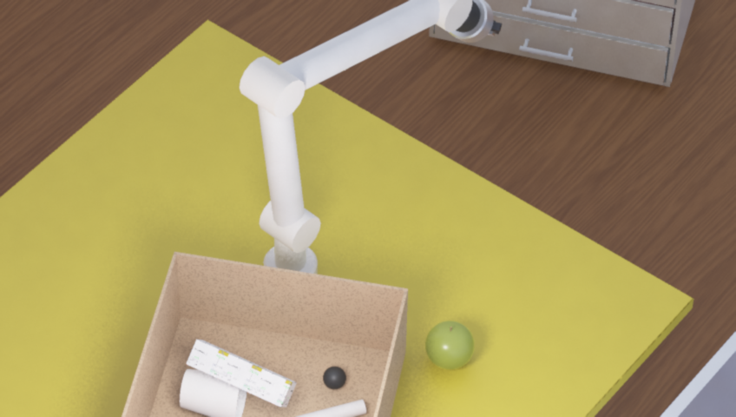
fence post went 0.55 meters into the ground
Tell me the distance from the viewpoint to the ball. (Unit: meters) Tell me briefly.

4.58 meters from the camera.

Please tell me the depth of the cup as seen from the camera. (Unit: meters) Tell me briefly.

Estimated at 4.51 meters.

